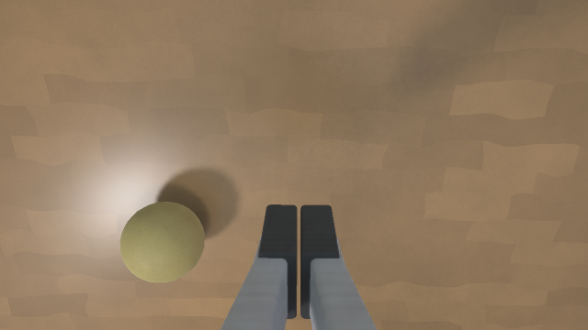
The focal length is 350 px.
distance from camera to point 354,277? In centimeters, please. 22.2
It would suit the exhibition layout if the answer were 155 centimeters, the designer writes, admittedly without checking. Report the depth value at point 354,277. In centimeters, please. 22.2
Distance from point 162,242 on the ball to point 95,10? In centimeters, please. 11.7
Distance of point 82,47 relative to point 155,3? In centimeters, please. 4.5
